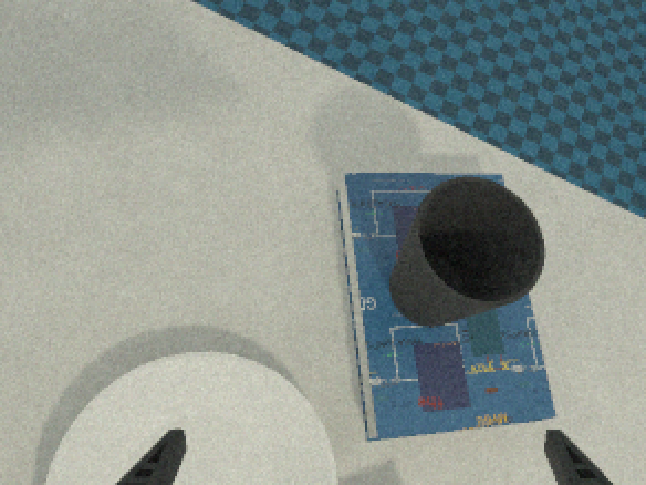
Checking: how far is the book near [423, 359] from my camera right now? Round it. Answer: I'd say 38 cm.
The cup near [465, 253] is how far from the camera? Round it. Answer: Its depth is about 39 cm.
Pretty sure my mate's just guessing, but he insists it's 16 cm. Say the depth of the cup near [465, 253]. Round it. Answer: 39 cm from the camera.
